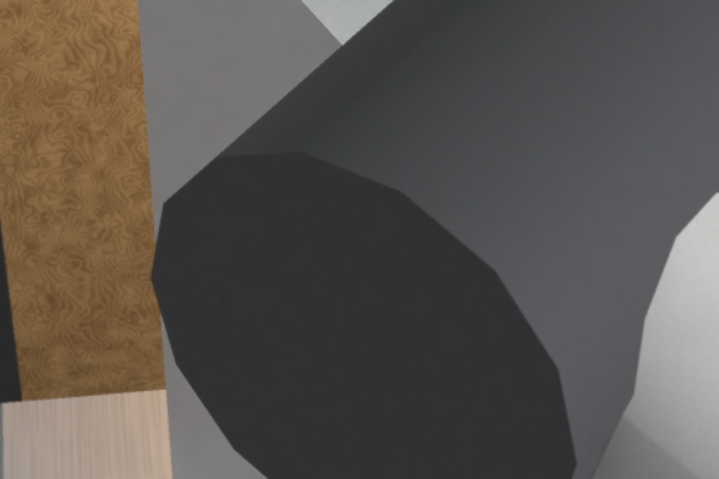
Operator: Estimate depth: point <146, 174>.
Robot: 154.8 cm.
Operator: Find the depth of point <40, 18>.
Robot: 146.5 cm.
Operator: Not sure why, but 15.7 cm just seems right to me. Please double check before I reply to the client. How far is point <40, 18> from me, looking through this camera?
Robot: 146.5 cm.
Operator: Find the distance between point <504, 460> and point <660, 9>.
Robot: 10.2 cm.
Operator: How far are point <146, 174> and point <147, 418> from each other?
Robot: 33.6 cm.
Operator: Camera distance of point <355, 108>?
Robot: 48.9 cm.
